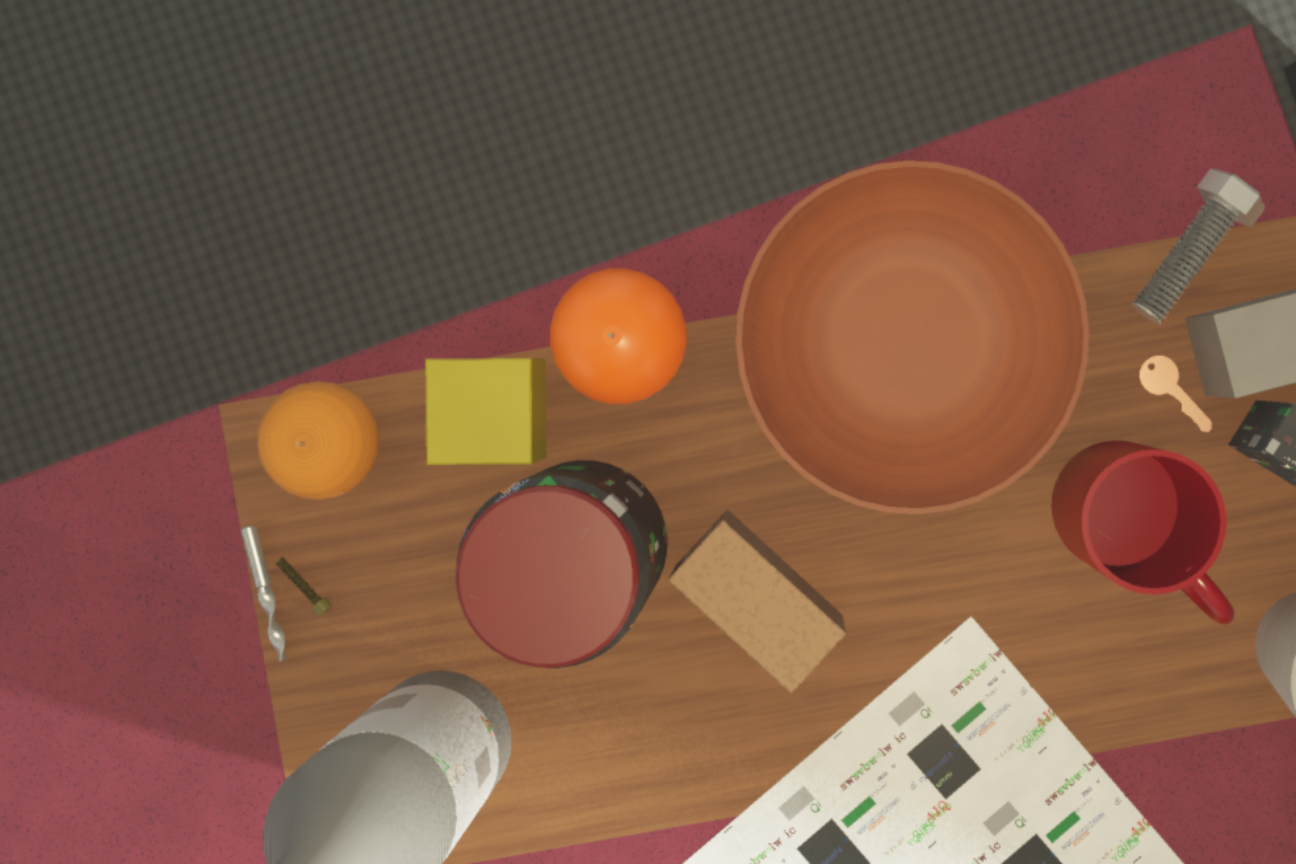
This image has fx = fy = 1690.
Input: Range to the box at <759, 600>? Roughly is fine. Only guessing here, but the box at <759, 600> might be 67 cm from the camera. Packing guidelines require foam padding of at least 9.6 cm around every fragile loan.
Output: Measured from the camera, the box at <759, 600> is 85 cm away.
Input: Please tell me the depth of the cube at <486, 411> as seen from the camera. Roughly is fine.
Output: The depth of the cube at <486, 411> is 86 cm.
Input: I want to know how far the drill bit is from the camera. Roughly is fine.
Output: The z-distance from the camera to the drill bit is 90 cm.
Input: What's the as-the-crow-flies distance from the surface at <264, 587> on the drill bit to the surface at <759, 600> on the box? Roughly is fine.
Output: In the real scene, the surface at <264, 587> on the drill bit and the surface at <759, 600> on the box are separated by 27 cm, point to point.
